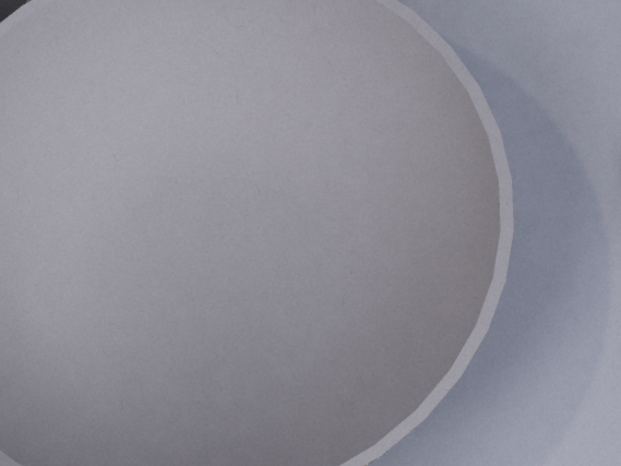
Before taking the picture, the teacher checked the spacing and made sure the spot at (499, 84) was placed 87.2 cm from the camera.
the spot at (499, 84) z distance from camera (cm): 87.2
